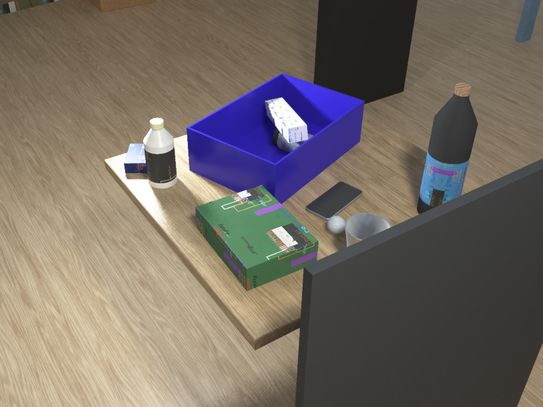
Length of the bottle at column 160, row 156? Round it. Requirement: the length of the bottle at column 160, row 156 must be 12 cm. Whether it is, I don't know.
around 17 cm
